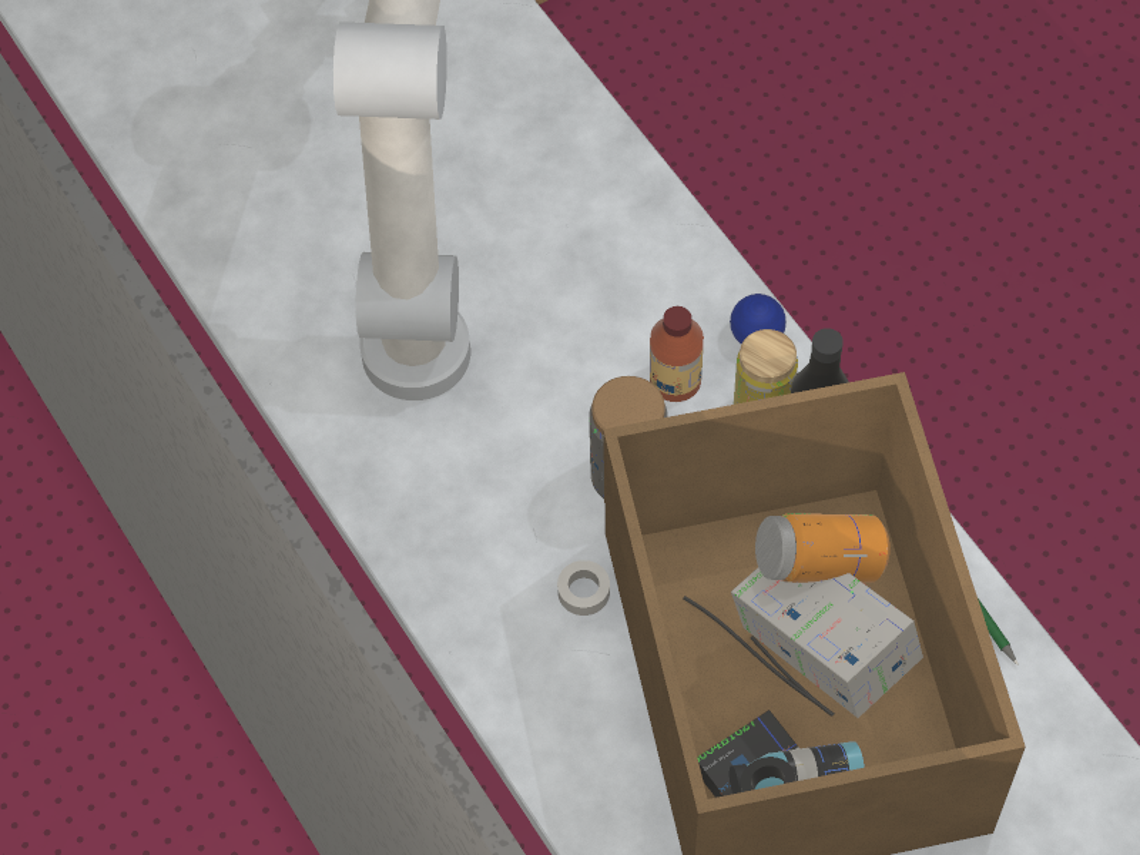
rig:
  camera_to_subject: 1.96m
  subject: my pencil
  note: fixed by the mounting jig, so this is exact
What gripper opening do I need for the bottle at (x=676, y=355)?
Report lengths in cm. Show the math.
Distance: about 252.4 cm
Edges: (650, 354), (701, 354)
Size in the image = 701 - 650 = 51 px
Focal length: about 2410 px
Real size = distance * size in the image / focal length = 252.4 * 51 / 2410 = 5.3 cm
